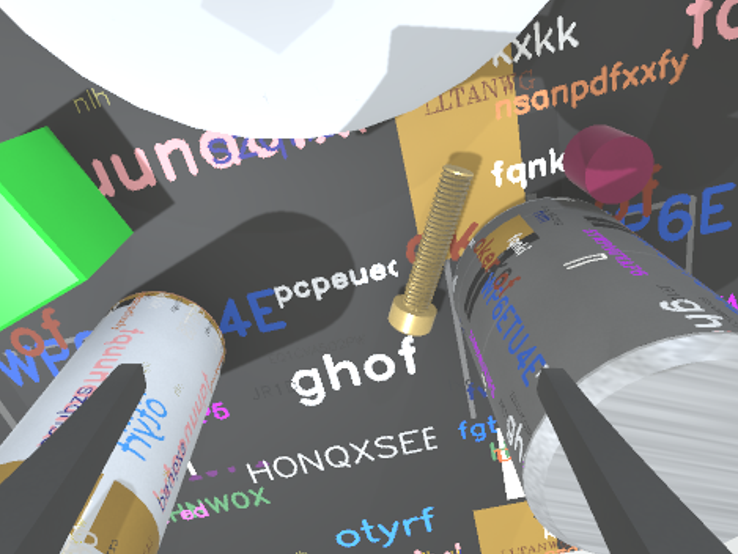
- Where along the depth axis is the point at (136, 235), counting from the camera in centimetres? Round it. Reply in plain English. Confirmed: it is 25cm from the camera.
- No need to estimate: it's 25cm.
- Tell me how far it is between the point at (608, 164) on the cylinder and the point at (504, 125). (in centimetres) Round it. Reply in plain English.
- 5cm
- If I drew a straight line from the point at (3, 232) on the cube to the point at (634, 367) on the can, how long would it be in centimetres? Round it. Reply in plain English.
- I get 21cm.
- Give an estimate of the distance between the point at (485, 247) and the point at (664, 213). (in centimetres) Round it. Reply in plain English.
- Straight line: 9cm.
